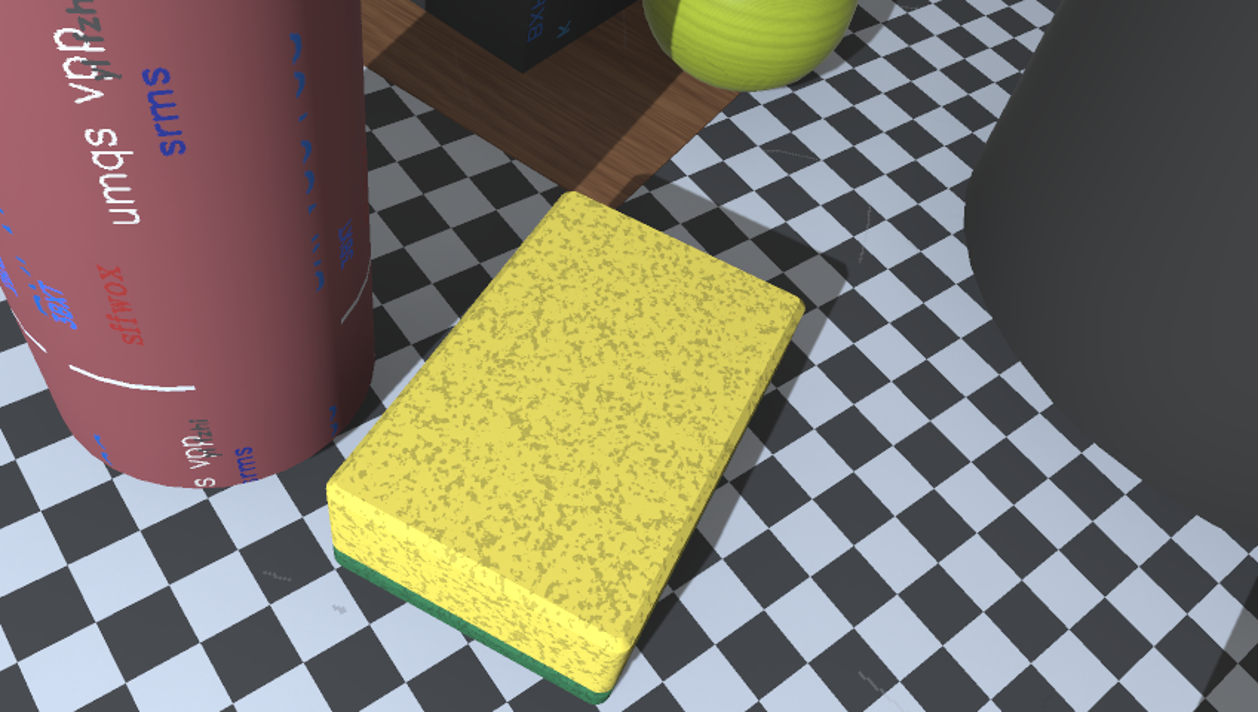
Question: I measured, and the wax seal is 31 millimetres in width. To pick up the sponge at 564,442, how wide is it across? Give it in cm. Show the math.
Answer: Distance ≈ 21.8 cm
Edge pixels: (425, 363), (707, 507)
Size in pixels = √((707 − 425)² + (507 − 363)²) = 317 px
Focal length ≈ 1050 px
Real size = distance × size in pixels / focal length = 21.8 × 317 / 1050 = 6.6 cm
